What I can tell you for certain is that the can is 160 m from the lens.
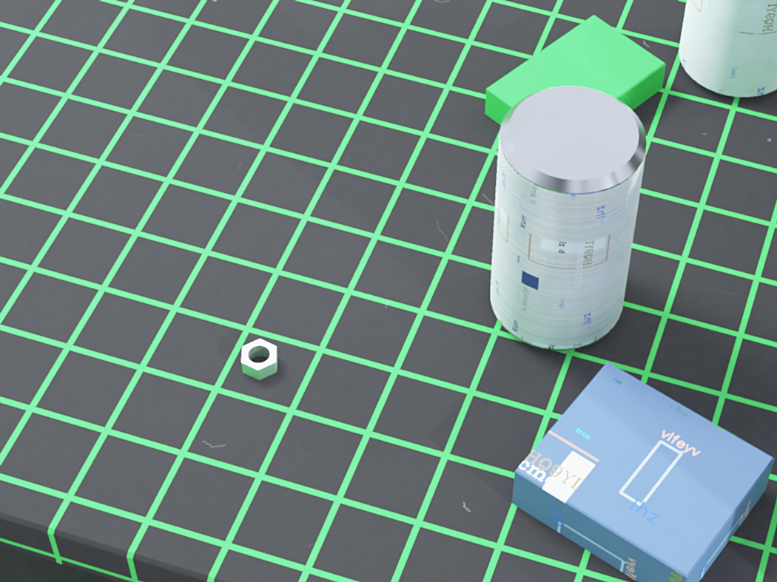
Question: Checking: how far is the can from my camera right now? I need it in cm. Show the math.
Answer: 160 m can't be right, so I'll go by the picture.
Actual size ≈ 6.4 cm
Endpoints: (495, 207), (634, 228)
Apparent size = √((634 - 495)² + (228 - 207)²) = 141 px
Focal length ≈ 1750 px
Distance = focal length × actual size / apparent size = 1750 × 6.4 / 141 = 79.4 cm
